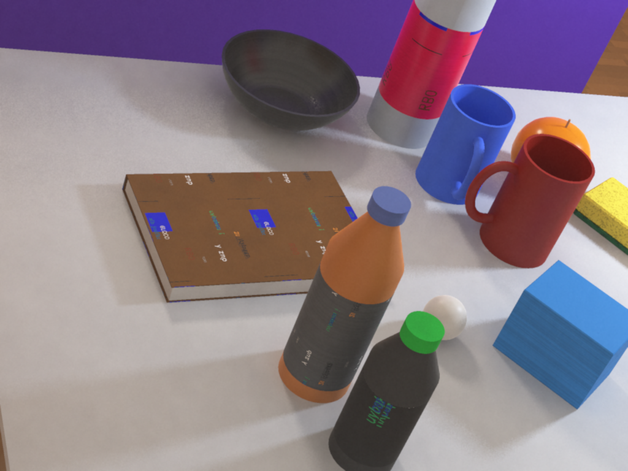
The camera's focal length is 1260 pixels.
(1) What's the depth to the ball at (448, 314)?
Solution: ~109.7 cm.
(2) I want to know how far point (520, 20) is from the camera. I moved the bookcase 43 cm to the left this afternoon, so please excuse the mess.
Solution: ~166.4 cm.
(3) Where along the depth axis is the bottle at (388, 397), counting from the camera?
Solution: ~92 cm.
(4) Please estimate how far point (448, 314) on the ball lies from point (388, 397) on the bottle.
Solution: ~19.4 cm.
